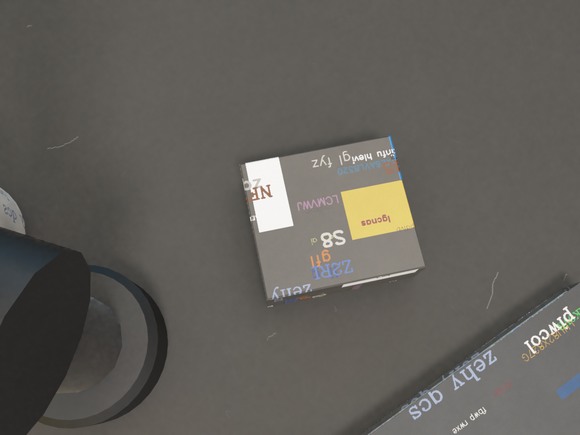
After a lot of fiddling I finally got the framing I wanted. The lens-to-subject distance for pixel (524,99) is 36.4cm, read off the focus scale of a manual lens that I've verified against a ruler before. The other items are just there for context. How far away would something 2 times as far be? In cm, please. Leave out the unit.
72.8

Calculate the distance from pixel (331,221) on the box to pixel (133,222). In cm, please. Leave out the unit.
11.4

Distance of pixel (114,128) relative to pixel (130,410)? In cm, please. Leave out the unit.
16.1

